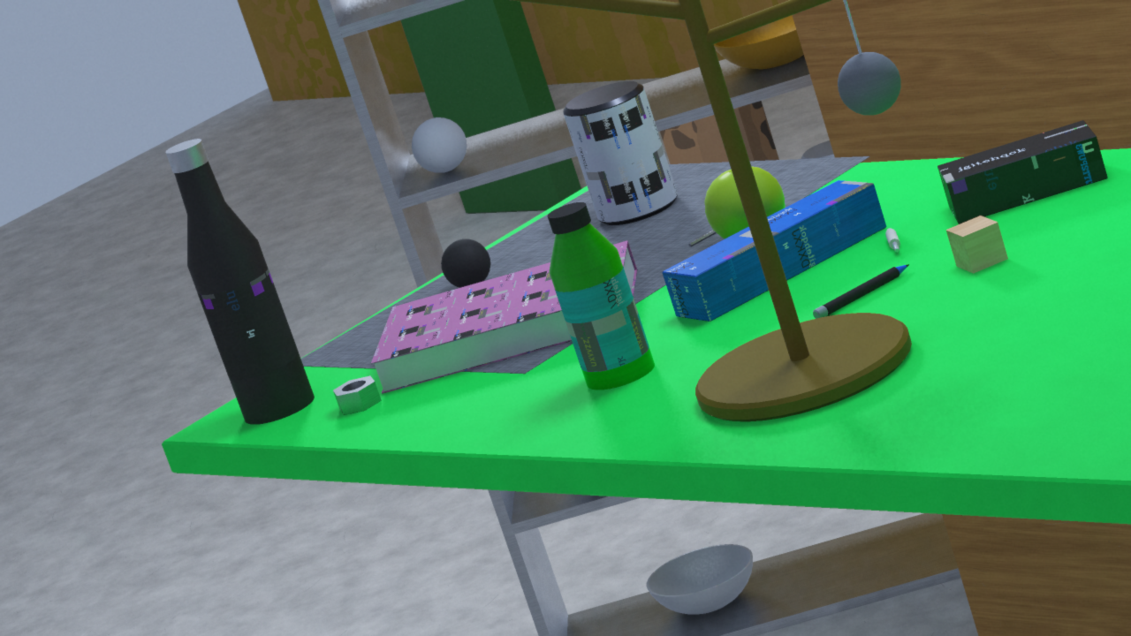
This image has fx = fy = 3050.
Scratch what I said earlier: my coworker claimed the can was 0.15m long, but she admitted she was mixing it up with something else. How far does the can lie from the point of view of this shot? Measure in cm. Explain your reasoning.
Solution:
Physical size ~ 12.1 cm
Opposite edges: (599, 88), (642, 219)
Apparent size = sqrt((642 - 599)**2 + (219 - 88)**2) = 138 px
Distance = focal length * physical size / apparent size = 3050 * 12.1 / 138 = 267.4 cm
